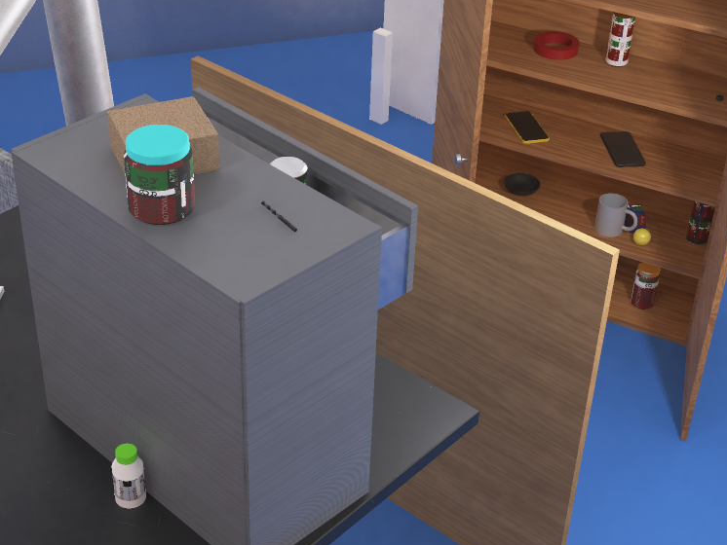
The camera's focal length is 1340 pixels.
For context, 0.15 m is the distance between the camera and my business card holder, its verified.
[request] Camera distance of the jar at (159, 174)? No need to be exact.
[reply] Around 1.6 m.
